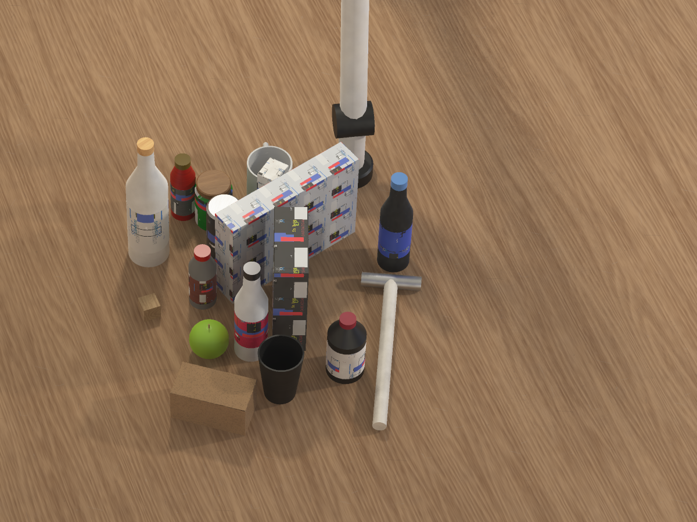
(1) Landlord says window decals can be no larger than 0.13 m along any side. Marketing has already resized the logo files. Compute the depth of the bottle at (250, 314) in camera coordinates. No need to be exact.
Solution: About 4.8 m.
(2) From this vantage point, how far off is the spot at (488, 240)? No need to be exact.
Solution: About 5.1 m.
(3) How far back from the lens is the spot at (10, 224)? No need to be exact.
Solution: About 5.1 m.
